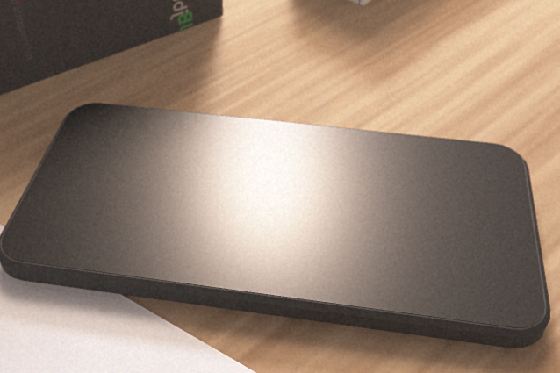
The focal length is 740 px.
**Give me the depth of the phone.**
That's 22.2 cm.

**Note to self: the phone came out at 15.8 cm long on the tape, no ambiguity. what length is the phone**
15.8 cm.

